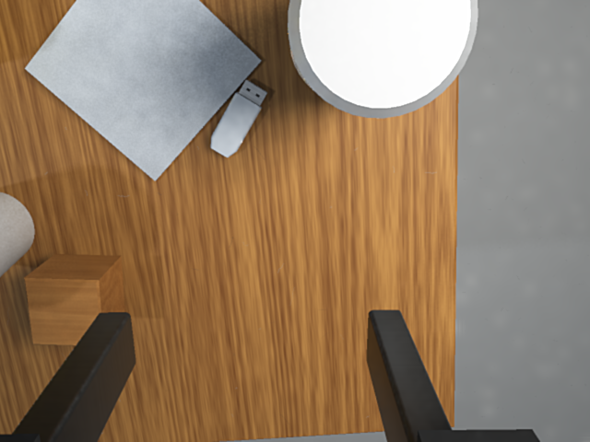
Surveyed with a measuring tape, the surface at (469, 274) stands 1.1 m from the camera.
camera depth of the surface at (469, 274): 1.1 m
